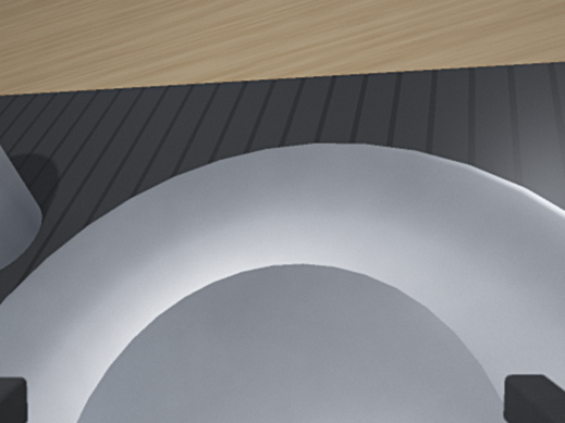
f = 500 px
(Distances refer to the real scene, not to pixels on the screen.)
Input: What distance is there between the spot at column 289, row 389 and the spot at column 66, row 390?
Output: ~3.4 inches.
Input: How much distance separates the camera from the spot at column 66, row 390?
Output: ~7.4 inches.
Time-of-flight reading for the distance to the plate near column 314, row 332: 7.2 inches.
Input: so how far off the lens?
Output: 7.2 inches.
